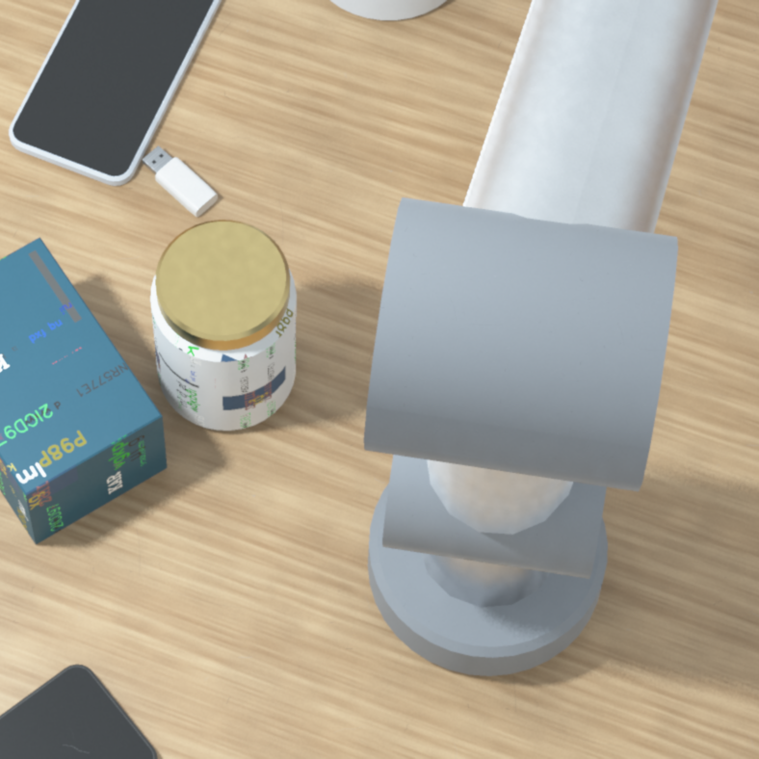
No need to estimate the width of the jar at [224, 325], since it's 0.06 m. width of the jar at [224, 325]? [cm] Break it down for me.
Physical size = 6.0 cm, as given
There's nothing to calculate: the width is 6.0 cm.
